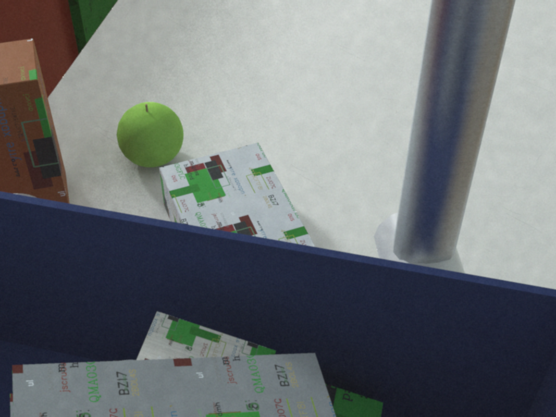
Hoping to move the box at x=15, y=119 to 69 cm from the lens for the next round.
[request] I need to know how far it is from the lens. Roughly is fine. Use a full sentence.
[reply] The distance between the lens and the box at x=15, y=119 is 84 cm.
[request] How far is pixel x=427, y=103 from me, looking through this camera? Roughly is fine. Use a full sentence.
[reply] In camera coordinates, pixel x=427, y=103 has a depth of 63 cm.
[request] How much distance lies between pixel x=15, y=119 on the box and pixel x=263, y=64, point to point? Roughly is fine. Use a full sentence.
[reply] A string stretched from pixel x=15, y=119 on the box to pixel x=263, y=64 would measure 40 cm.
